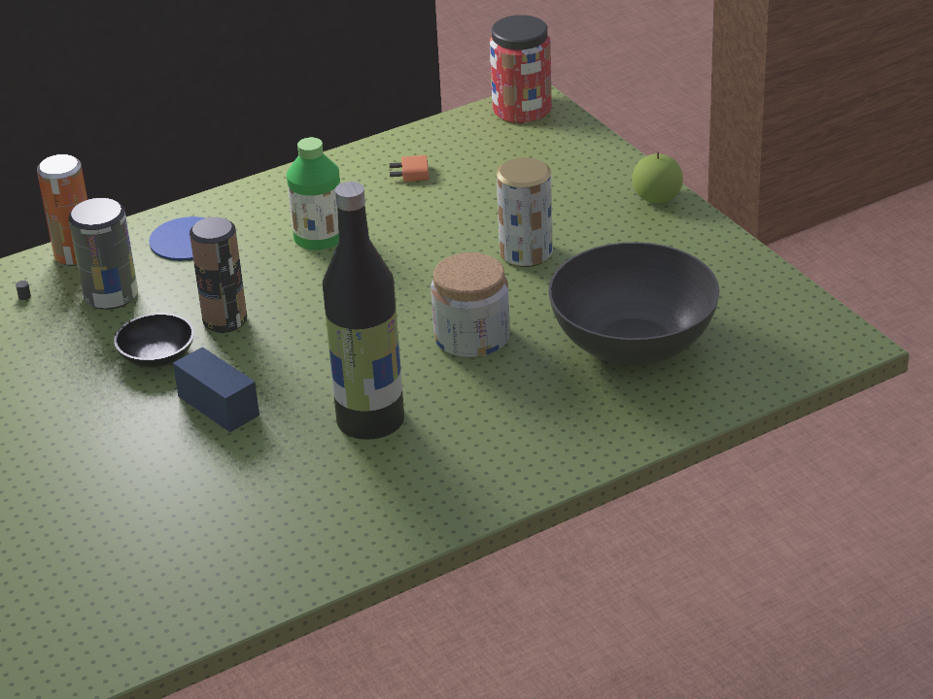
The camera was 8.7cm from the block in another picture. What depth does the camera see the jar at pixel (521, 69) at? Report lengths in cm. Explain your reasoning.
Real size ~ 8.0 cm
Edge pixels: (491, 69), (550, 68)
Size in pixels = sqrt((550 - 491)**2 + (69 - 68)**2) = 59 px
Focal length ~ 2060 px
Distance from the camera = focal length * real size / size in pixels = 2060 * 8.0 / 59 = 279.3 cm
